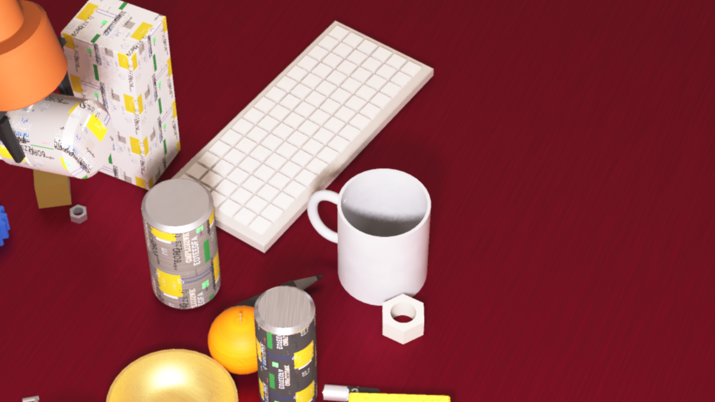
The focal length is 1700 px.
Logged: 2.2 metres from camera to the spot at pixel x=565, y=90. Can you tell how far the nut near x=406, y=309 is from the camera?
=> 1.95 metres
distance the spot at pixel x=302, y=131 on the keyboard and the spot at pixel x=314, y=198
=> 0.19 metres
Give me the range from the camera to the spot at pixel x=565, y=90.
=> 2.2 metres
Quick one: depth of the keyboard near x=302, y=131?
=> 2.12 metres
